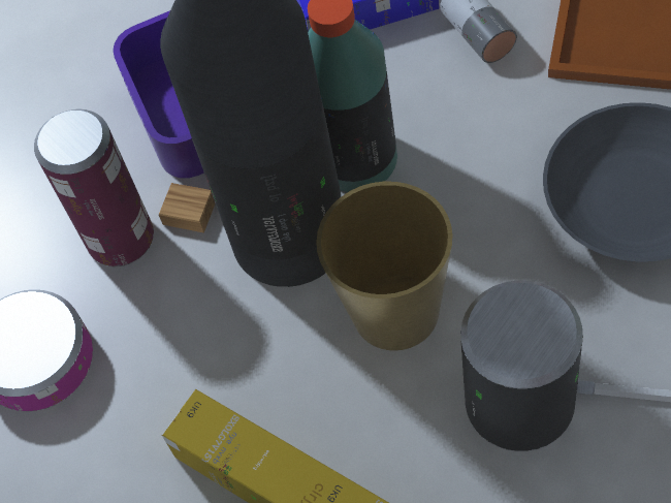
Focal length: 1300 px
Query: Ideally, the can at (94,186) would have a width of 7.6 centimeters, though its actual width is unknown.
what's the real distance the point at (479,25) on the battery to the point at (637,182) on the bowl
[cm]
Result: roughly 17.5 centimeters
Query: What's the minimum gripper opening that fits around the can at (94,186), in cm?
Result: roughly 5.2 centimeters
